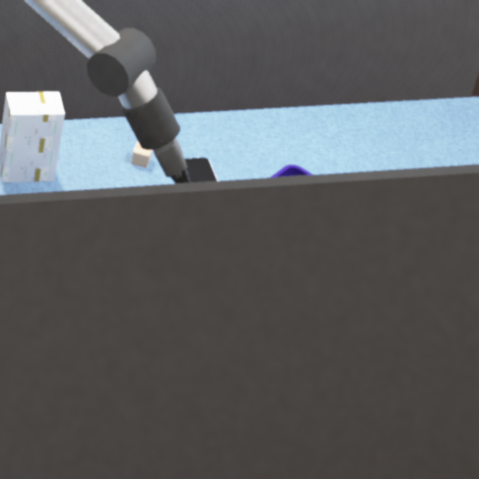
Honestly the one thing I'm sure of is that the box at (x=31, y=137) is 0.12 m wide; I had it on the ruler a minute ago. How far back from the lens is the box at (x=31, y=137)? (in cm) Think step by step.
Physical size = 12.0 cm (from the question)
Endpoints: (1, 133), (60, 140)
Size in the image = √((60 - 1)² + (140 - 133)²) = 59 px
Focal length ≈ 2300 px
Depth = focal length × physical size / size in the image = 2300 × 12.0 / 59 = 467.8 cm
